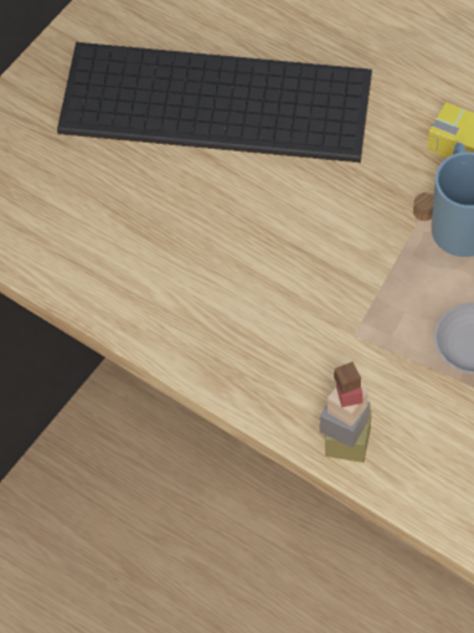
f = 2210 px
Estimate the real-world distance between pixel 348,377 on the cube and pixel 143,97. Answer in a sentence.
That's roughly 1.7 ft.
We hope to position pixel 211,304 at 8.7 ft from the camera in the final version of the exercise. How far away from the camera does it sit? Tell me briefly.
Roughly 8.1 ft from the viewpoint.
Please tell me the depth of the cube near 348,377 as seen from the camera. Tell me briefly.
About 7.4 ft from the camera.
